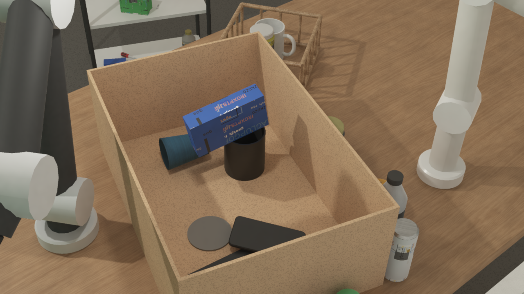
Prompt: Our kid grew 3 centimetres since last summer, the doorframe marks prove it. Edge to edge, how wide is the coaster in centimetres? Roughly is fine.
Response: about 9 centimetres

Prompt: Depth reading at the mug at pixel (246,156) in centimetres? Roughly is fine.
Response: about 147 centimetres

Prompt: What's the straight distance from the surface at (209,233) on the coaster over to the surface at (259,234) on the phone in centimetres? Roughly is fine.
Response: about 11 centimetres

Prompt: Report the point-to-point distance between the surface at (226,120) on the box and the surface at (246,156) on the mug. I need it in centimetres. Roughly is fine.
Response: about 11 centimetres

